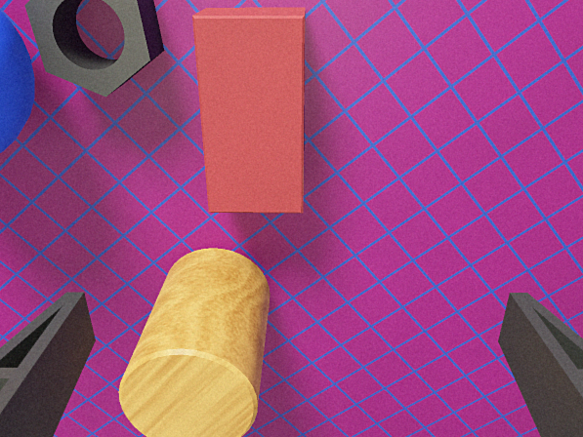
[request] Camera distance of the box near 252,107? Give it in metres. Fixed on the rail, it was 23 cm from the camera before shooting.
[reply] I'll go with the given 0.23 m.
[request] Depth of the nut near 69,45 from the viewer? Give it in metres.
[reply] 0.241 m from the camera.
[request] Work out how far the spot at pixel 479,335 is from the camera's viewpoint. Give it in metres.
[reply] The camera is 0.33 m from the spot at pixel 479,335.
